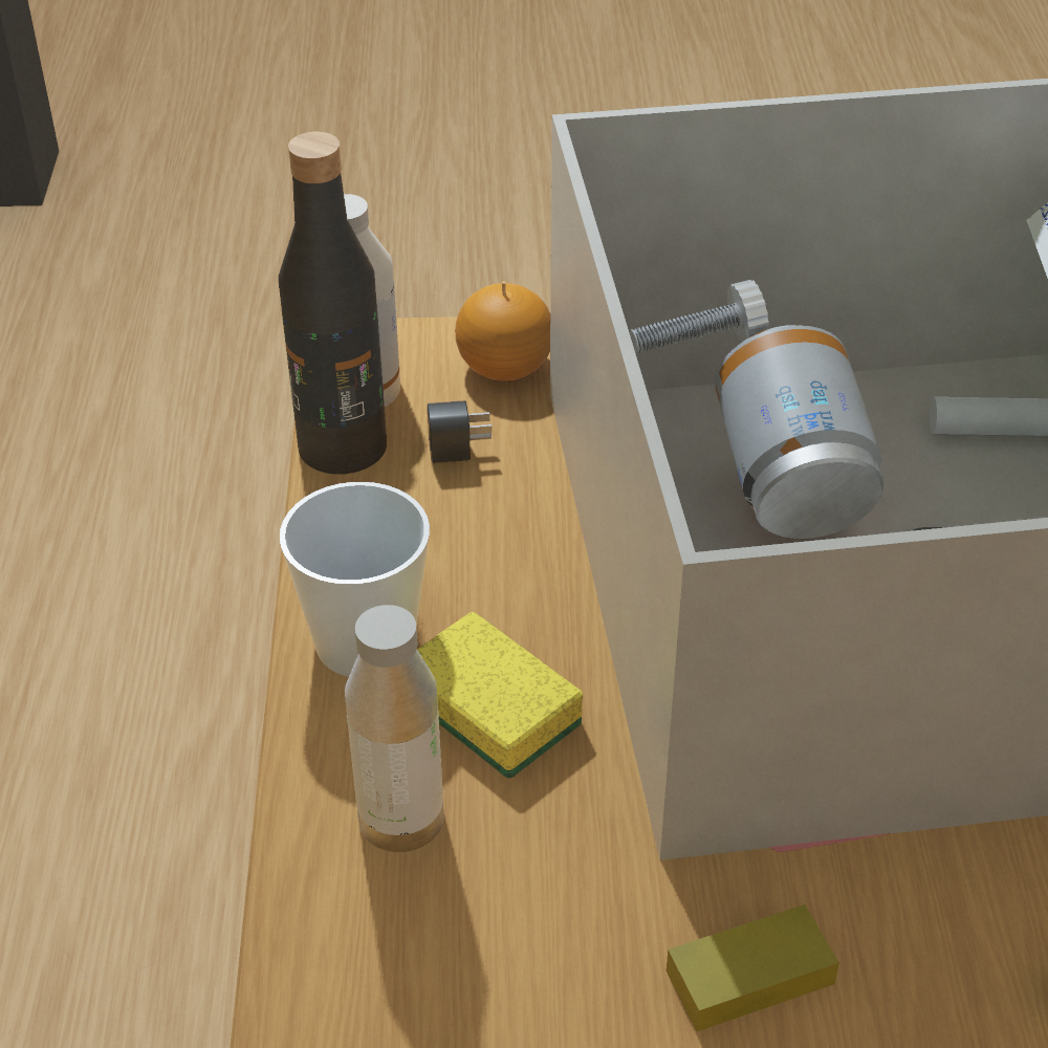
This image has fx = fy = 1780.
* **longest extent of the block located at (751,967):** 7.9 cm.
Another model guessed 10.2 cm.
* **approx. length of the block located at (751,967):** 7.9 cm.
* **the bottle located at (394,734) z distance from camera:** 88.9 cm.
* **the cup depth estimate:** 106.1 cm.
